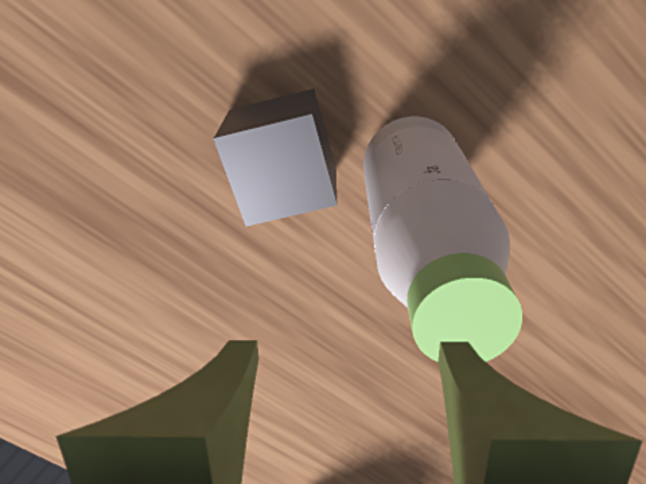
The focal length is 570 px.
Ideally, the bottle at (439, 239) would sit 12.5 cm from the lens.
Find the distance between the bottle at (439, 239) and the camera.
Approx. 16.4 cm
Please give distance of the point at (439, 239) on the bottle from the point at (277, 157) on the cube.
Approx. 8.1 cm
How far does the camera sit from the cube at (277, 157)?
Approx. 21.8 cm
